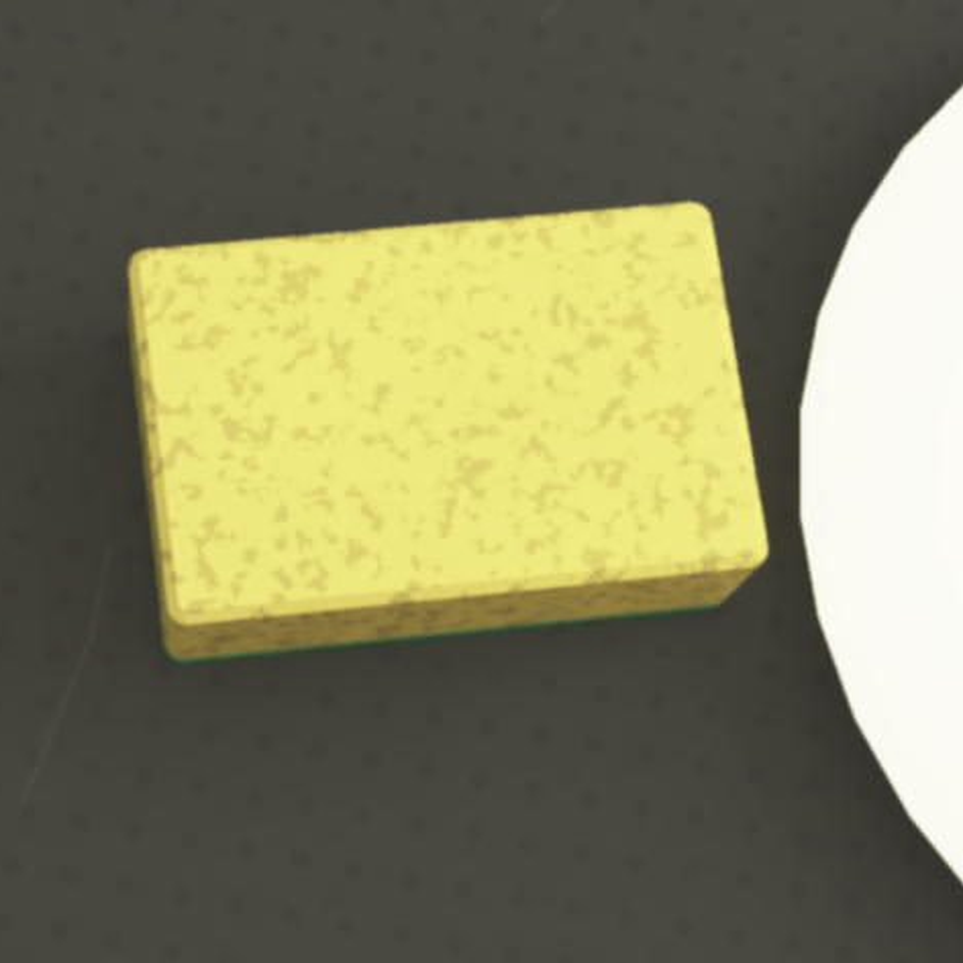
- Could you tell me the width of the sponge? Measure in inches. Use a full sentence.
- The width across the sponge works out to 3 in.
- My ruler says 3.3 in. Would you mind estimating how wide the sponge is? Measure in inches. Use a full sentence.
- The sponge measures 3.3 in across.
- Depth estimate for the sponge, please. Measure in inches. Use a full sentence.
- The distance between the lens and the sponge is 18.3 in.
